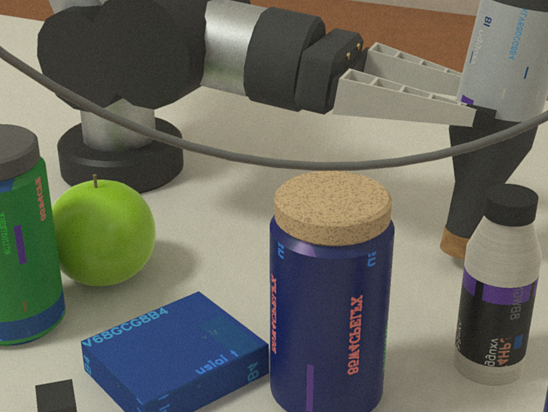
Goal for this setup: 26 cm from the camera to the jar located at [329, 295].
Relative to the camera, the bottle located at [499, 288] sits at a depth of 53.4 cm.
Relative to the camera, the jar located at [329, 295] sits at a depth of 48.4 cm.
